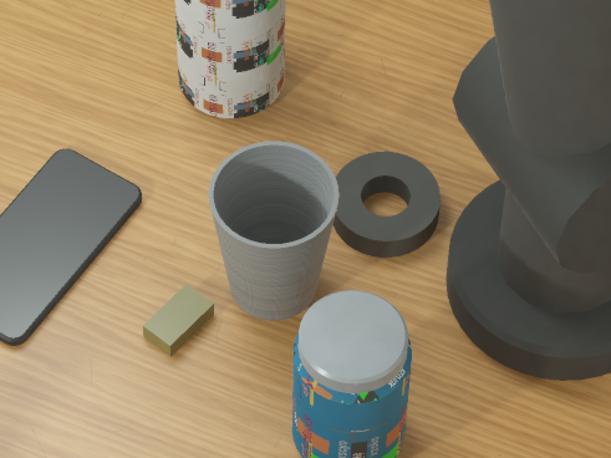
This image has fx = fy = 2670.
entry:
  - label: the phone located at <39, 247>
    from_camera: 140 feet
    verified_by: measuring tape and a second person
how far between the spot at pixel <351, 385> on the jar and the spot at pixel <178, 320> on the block 0.6 feet
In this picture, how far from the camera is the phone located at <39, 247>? 140 feet can't be right. It looks like about 5.6 feet.
